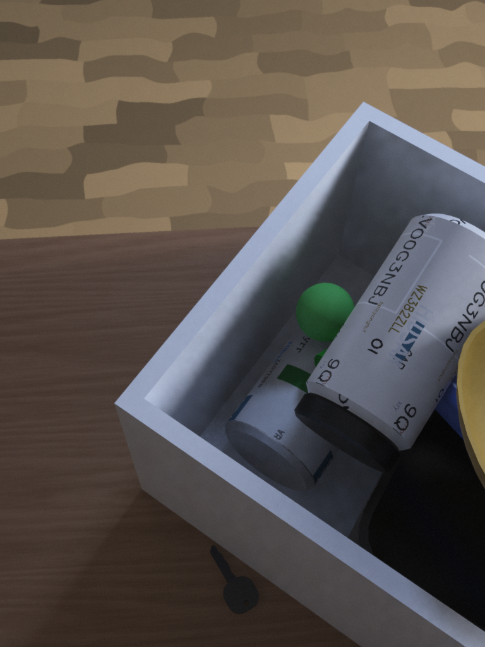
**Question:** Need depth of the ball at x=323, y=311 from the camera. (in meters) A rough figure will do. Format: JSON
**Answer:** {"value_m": 0.55}

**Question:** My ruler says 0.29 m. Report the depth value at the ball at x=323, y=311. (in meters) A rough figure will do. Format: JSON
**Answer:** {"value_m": 0.29}

